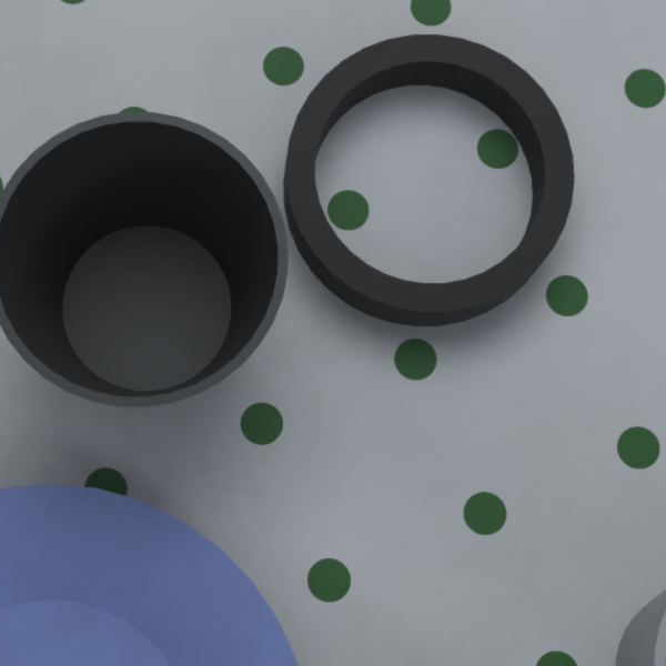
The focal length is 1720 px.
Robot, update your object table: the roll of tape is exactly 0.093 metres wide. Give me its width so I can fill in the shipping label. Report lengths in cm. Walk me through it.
Physical span: about 9.3 cm, as given
Answer: 9.3 cm
